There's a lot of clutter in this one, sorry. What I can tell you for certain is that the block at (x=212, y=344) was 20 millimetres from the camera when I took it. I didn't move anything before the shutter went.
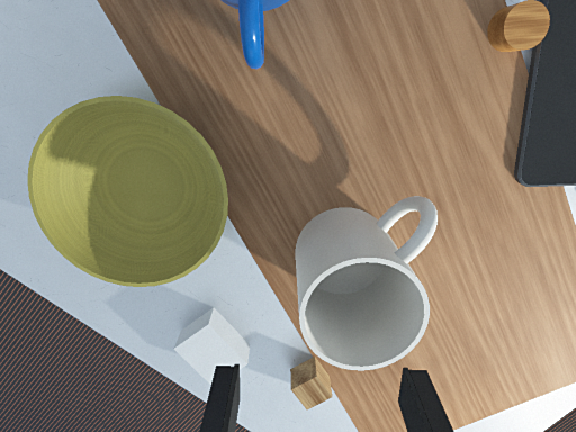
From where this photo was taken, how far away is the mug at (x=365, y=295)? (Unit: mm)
323 millimetres
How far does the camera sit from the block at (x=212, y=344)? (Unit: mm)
About 324 millimetres, going by the photo. Is 20 millimetres a typo?
